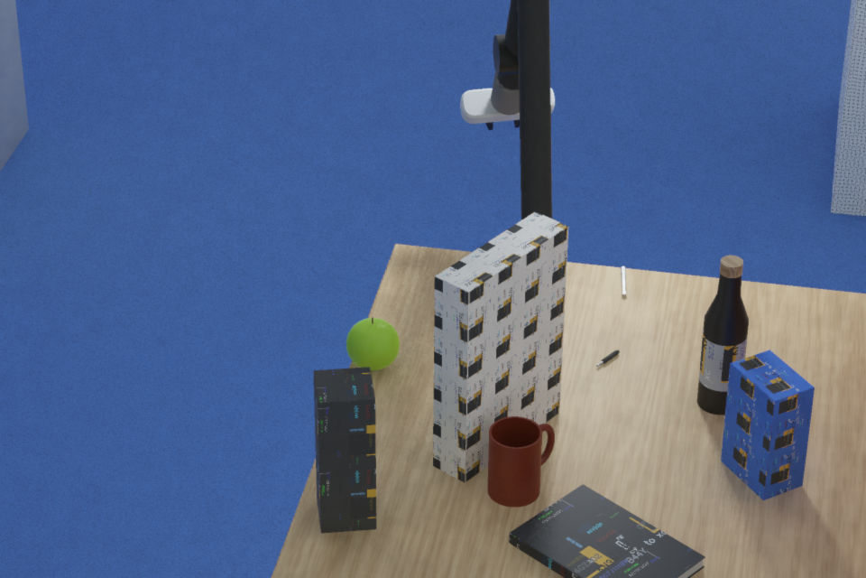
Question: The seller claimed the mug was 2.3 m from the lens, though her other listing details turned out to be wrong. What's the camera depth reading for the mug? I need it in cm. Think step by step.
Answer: Actual size ≈ 11.4 cm
Edges: (519, 506), (522, 418)
Size in pixels = √((522 - 519)² + (506 - 418)²) = 88 px
Focal length ≈ 2280 px
Distance from the camera = focal length × actual size / size in pixels = 2280 × 11.4 / 88 = 295.4 cm
